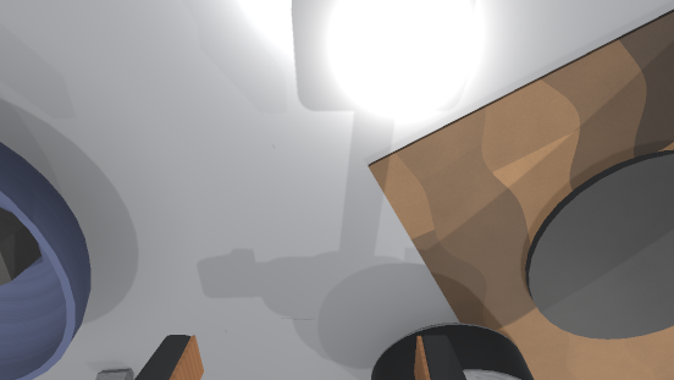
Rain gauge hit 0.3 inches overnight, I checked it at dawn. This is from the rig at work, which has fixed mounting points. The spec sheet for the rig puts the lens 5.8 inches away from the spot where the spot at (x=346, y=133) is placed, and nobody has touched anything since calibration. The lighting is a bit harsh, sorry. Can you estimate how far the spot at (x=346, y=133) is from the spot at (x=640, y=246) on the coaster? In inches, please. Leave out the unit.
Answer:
5.6
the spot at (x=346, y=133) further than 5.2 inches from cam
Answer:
Yep
